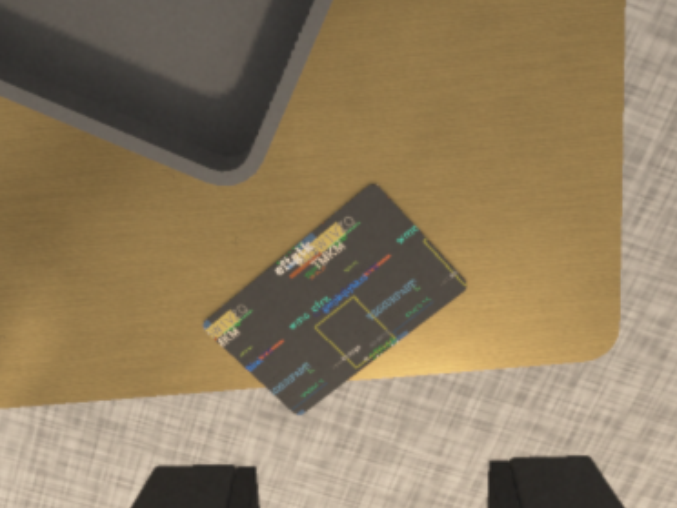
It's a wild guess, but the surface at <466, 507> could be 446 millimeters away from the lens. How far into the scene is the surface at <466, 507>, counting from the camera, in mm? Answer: That's 403 millimeters.
